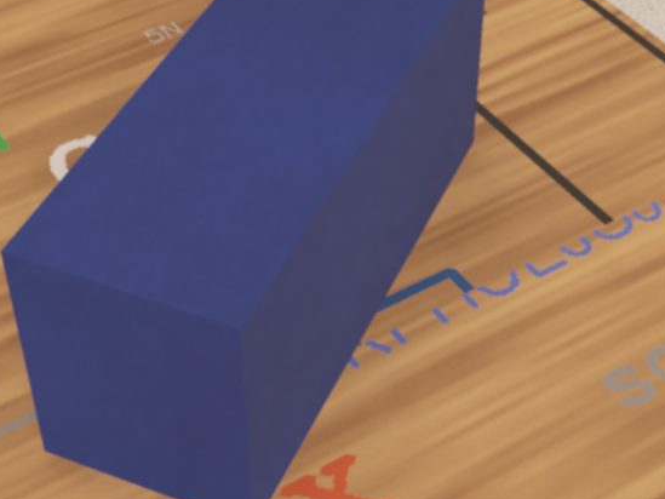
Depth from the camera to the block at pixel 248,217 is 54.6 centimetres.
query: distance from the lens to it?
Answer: 54.6 centimetres.
